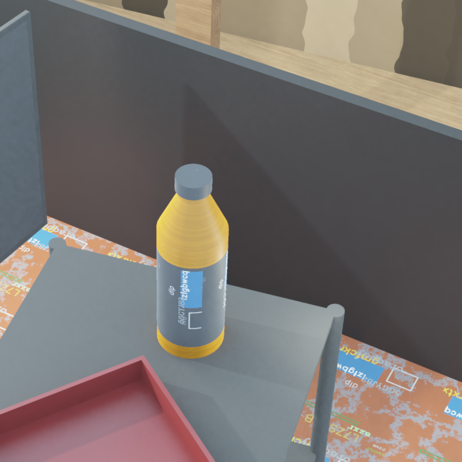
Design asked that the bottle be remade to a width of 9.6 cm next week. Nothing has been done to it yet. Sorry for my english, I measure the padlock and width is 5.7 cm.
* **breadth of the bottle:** 5.8 cm.
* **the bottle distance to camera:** 108.1 cm.
